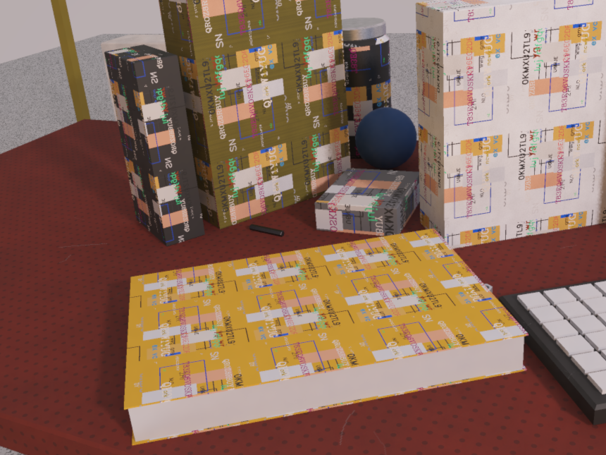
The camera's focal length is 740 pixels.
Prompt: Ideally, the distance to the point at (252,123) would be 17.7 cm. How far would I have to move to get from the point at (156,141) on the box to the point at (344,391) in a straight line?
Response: Around 30.2 cm.

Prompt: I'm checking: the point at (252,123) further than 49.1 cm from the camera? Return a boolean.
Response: True

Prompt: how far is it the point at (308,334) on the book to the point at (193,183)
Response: Around 24.8 cm.

